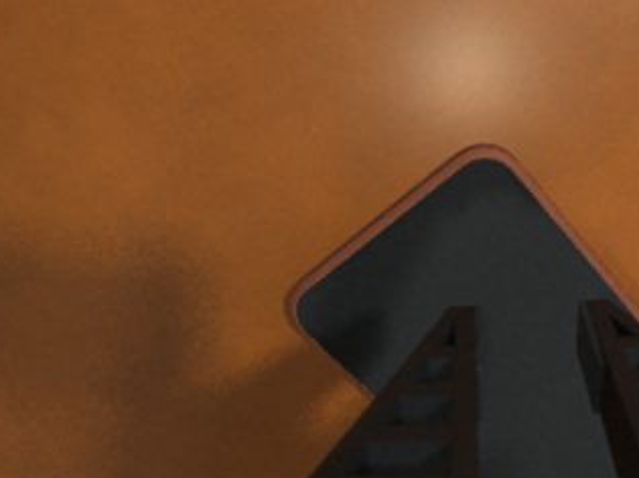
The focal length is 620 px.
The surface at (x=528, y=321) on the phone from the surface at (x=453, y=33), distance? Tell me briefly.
Roughly 7.6 centimetres.

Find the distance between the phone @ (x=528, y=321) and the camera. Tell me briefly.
That's 15.4 centimetres.

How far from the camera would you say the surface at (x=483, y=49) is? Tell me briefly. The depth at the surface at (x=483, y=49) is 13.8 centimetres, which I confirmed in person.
According to the information above, 13.8 centimetres.

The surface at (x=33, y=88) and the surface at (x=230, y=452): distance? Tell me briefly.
12.8 centimetres

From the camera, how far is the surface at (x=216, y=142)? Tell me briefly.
The camera is 16.1 centimetres from the surface at (x=216, y=142).

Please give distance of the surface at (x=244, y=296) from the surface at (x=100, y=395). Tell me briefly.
I get 7.3 centimetres.

